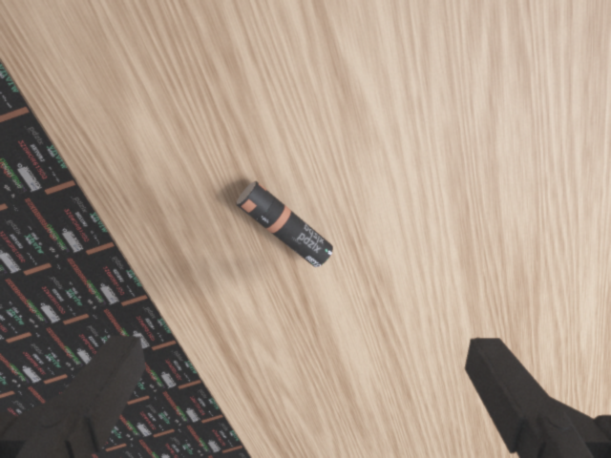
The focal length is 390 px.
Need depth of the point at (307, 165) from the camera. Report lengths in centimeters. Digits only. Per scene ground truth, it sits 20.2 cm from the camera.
20.2
